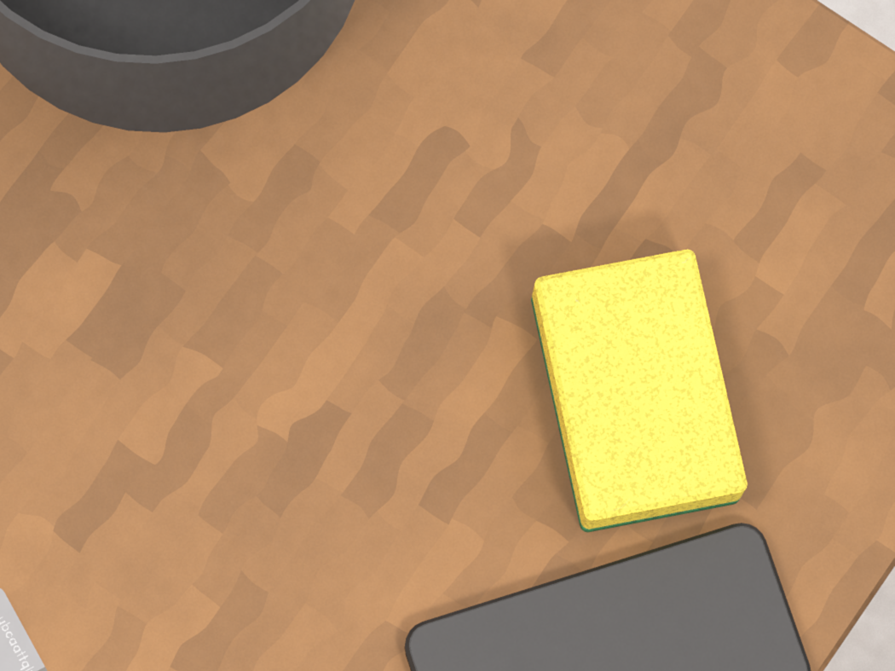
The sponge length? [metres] About 0.1 m.
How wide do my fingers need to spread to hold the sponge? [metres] Roughly 0.06 m.
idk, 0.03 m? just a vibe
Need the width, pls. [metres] It's about 0.06 m across.
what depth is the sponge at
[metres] The depth is 1.4 m.
